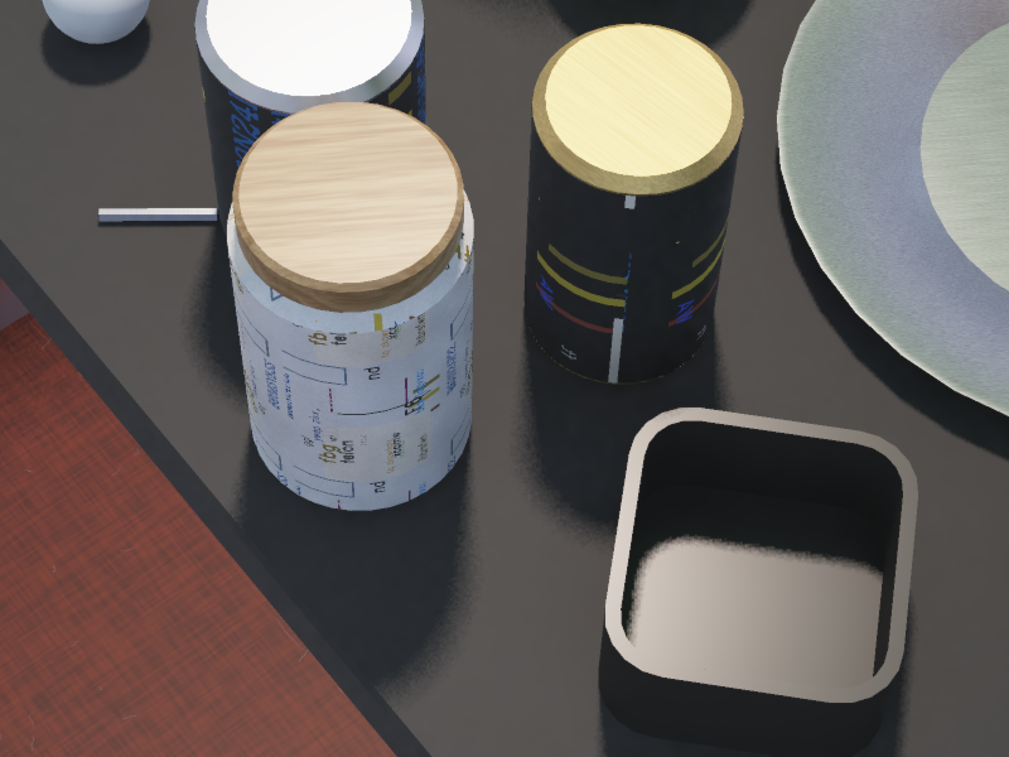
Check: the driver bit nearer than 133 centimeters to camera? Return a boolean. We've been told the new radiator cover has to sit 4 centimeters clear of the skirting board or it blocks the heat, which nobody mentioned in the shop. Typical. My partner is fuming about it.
True

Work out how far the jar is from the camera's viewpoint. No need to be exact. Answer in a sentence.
The jar sits about 80 centimeters away.

